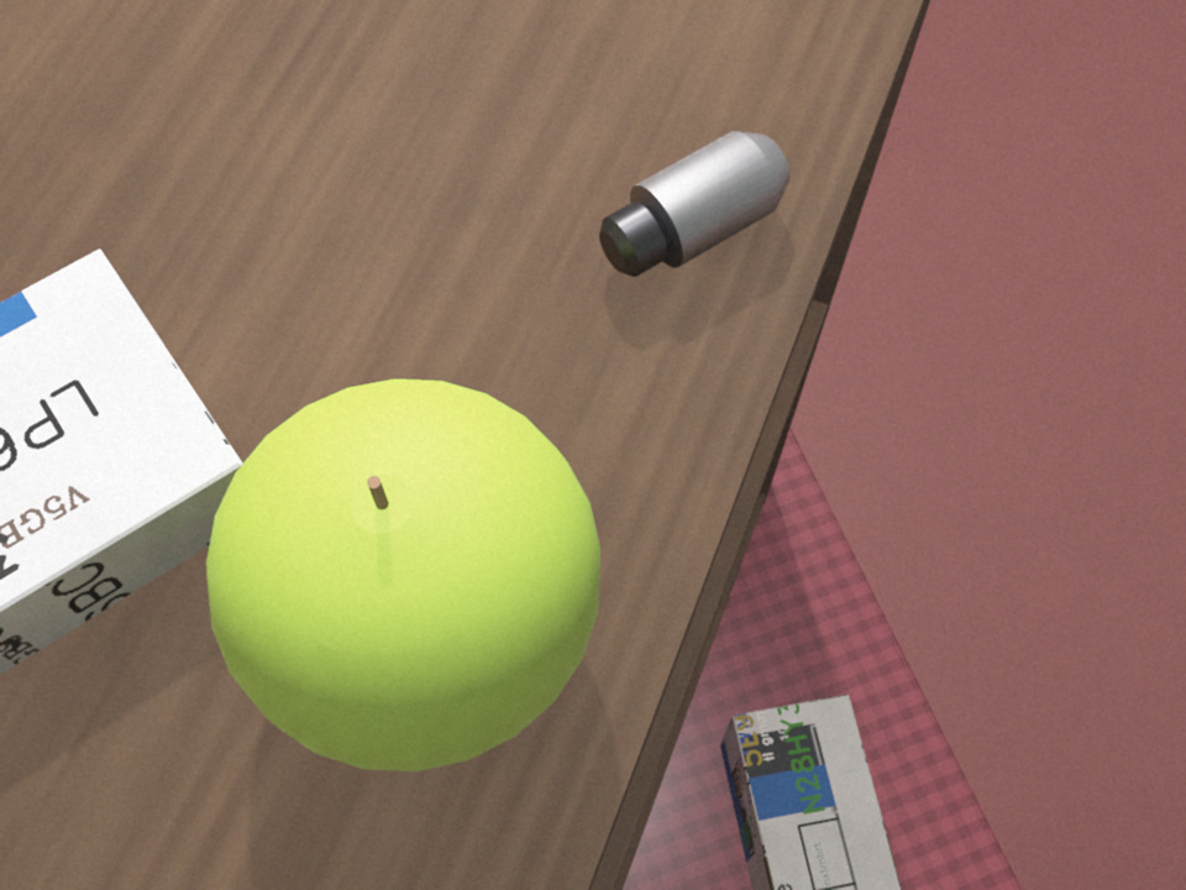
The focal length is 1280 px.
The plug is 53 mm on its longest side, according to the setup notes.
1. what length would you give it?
53 mm.
